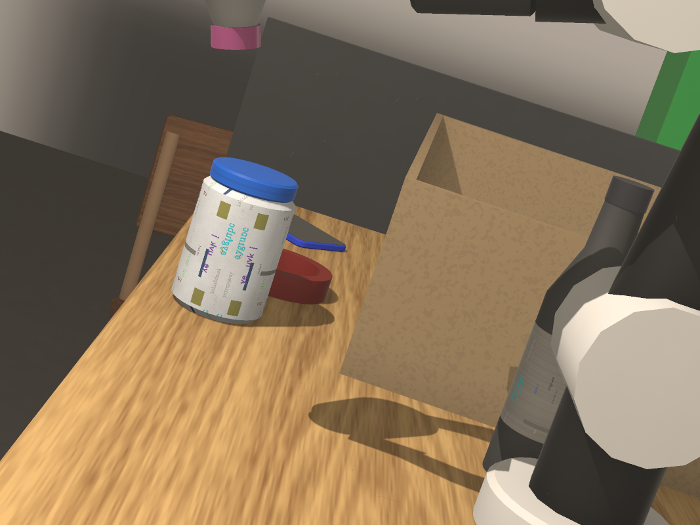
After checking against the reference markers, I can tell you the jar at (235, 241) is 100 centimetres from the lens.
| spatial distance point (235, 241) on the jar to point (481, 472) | 27.9 centimetres. |
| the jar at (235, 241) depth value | 100 centimetres. |
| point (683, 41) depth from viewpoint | 63.8 centimetres. |
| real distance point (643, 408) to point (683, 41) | 21.5 centimetres. |
